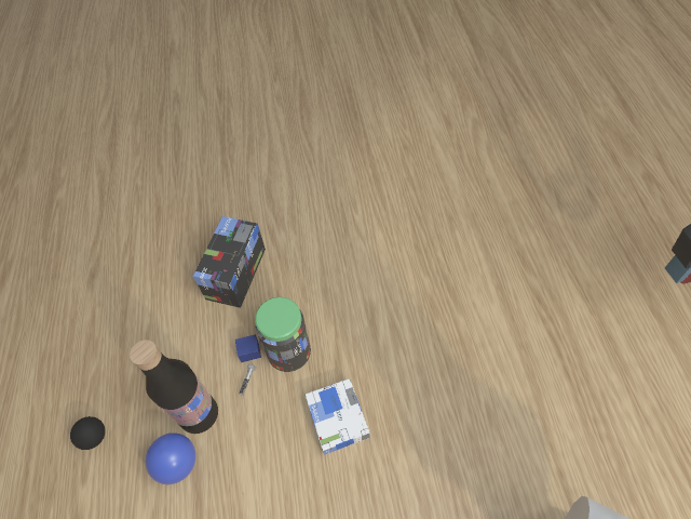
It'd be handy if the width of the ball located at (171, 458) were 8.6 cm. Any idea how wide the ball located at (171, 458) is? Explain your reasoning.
Distance from the camera: about 71.4 cm
Edges: (149, 447), (191, 469)
Span in pixels = sqrt((191 - 149)^2 + (469 - 447)^2) = 47 px
Focal length: about 530 px
Real span = distance from the camera * span in pixels / focal length = 71.4 * 47 / 530 = 6.3 cm
